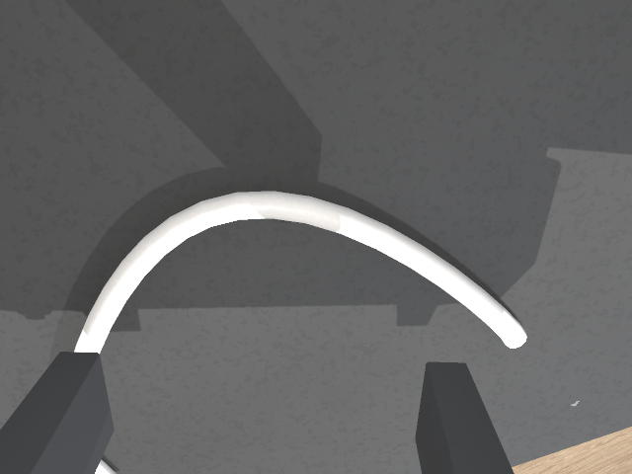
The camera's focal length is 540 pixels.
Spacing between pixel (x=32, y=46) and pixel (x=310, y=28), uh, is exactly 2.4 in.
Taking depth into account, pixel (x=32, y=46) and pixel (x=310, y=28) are 2.4 in apart.
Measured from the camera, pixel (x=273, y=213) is 5.3 in away.
